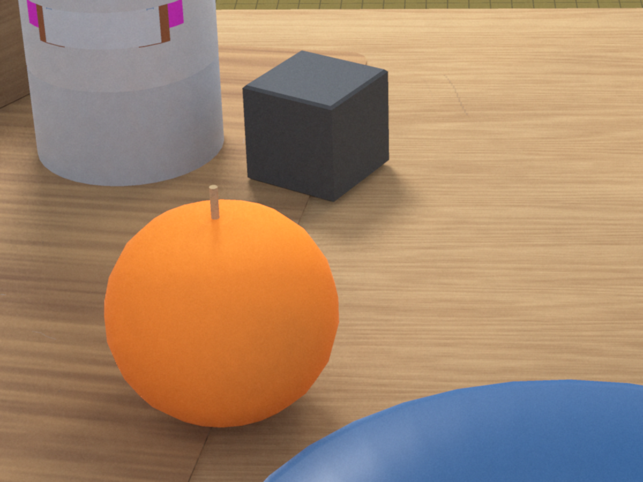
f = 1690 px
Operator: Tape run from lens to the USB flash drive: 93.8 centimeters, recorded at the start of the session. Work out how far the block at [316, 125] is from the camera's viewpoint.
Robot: about 62.8 centimeters
